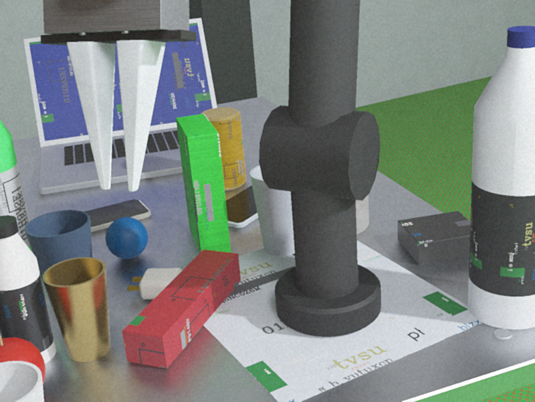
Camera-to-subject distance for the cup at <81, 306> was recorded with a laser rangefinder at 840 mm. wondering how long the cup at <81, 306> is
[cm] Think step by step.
Depth = 84.0 cm (your figure)
Edge pixels: (69, 259), (102, 355)
Span in pixels = √((102 − 69)² + (355 − 259)²) = 102 px
Focal length ≈ 770 px
Real span = depth × span in pixels / focal length = 84.0 × 102 / 770 = 11.1 cm
